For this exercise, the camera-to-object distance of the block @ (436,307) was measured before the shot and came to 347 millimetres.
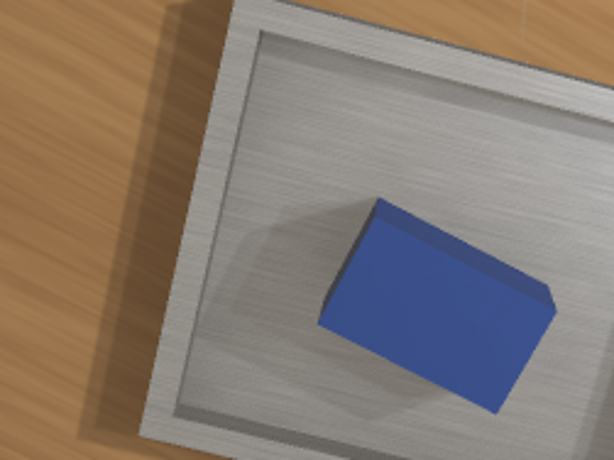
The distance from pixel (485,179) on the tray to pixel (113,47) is 115 millimetres.
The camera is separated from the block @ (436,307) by 347 millimetres.
